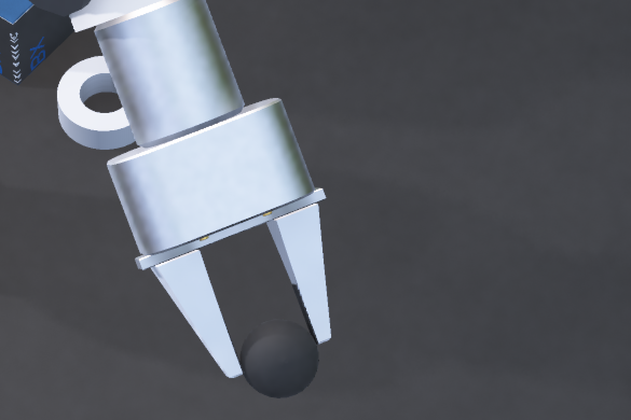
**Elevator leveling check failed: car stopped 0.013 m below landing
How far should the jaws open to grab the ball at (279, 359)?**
0.04 m

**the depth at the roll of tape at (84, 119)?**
2.16 m

